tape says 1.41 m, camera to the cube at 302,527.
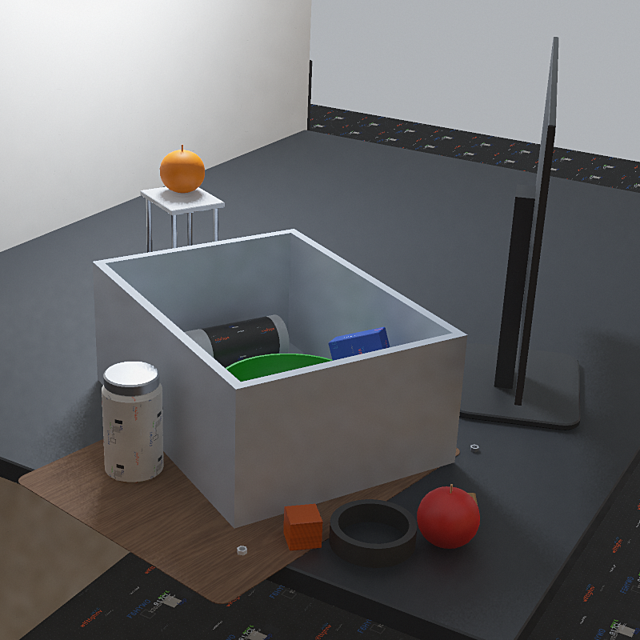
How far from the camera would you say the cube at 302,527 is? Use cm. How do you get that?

Distance from the camera ≈ 141.0 cm (your figure)
No estimate is needed, so the answer is 141.0 cm.
